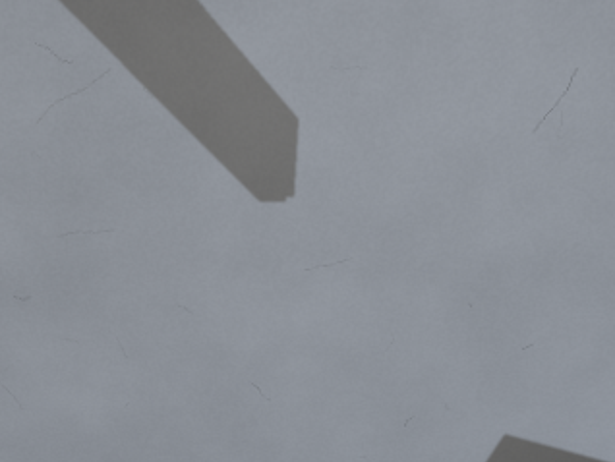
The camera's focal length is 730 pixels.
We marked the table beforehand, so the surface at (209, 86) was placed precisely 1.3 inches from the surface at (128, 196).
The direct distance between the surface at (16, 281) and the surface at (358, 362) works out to 3.6 inches.
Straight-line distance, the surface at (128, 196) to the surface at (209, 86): 1.3 inches.
